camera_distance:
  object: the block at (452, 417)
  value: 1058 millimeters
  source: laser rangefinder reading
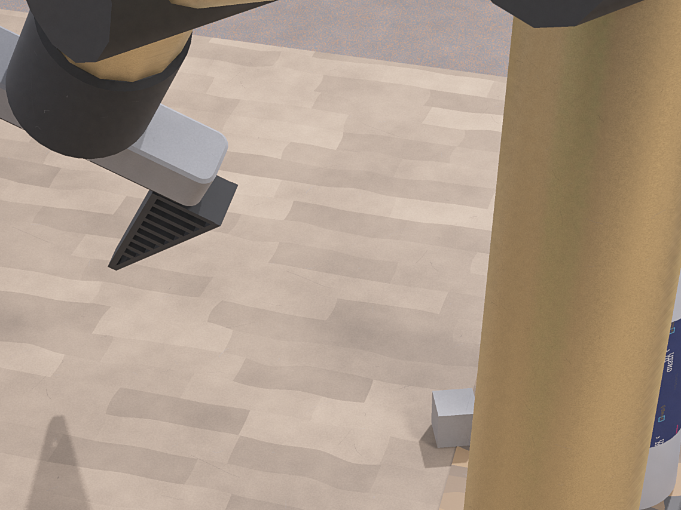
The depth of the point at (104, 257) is 1212 millimeters.
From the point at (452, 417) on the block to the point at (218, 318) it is 171 millimeters.
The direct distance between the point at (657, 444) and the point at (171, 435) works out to 253 millimeters.
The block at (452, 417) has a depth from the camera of 1058 millimeters.
